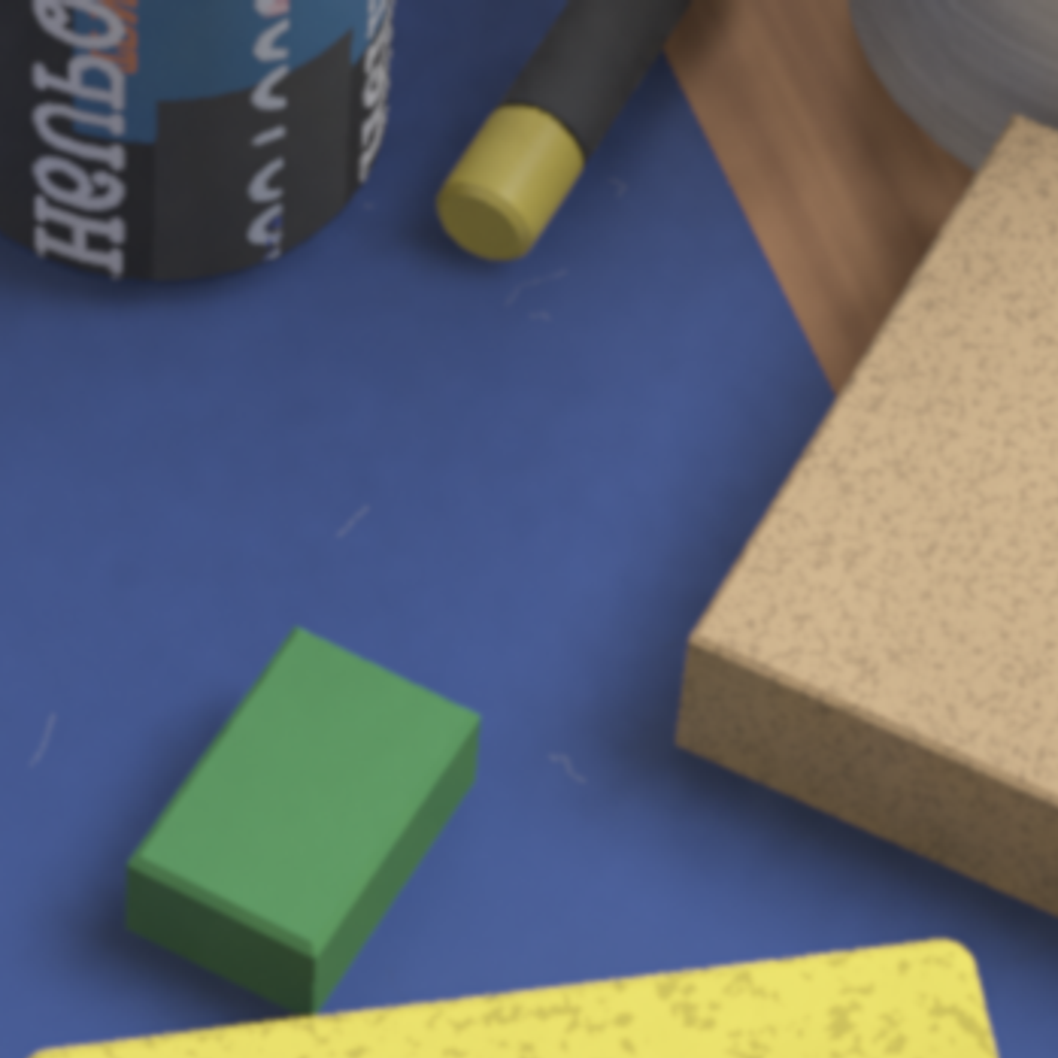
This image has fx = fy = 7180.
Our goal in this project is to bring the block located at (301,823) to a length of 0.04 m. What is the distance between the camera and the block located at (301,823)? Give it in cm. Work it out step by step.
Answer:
Physical span: about 3.8 cm
Edge pixels: (204, 965), (400, 677)
Span in the image = sqrt((400 - 204)^2 + (965 - 677)^2) = 348 px
Distance from the camera = focal length * physical span / span in the image = 7180 * 3.8 / 348 = 78.4 cm
